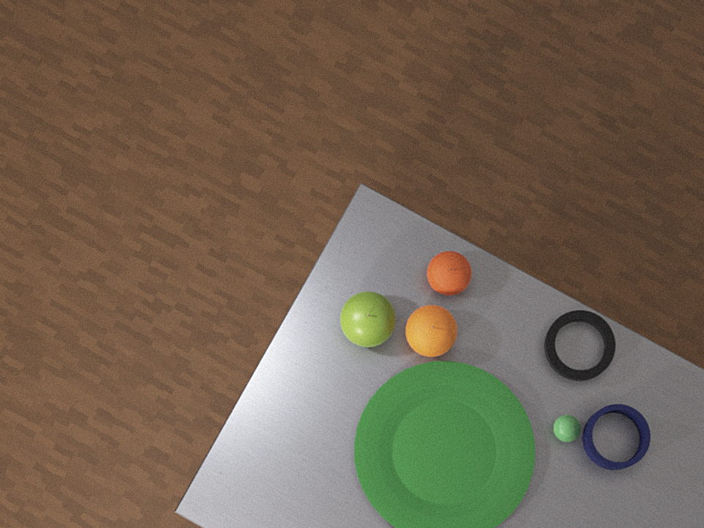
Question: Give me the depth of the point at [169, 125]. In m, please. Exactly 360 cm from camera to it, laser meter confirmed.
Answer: 3.6 meters

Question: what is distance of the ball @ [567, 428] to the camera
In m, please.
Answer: 2.72 meters

